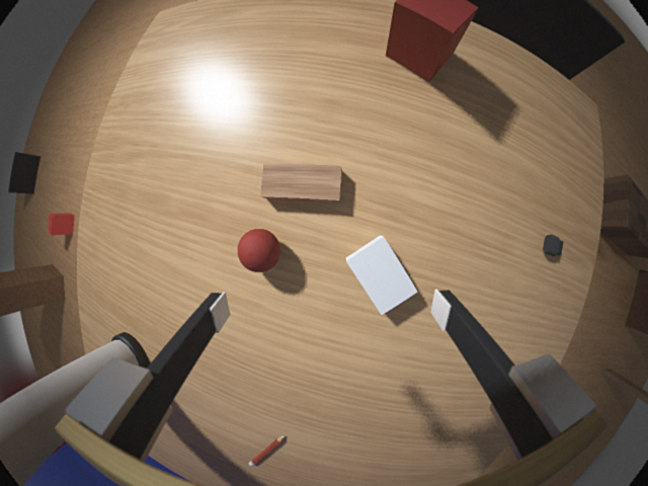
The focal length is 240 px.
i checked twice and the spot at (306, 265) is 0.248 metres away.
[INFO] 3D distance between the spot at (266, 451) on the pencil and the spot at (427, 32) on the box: 0.553 metres.
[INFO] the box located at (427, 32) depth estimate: 0.15 metres.
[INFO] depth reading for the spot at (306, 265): 0.248 metres.
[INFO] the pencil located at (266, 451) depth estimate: 0.264 metres.
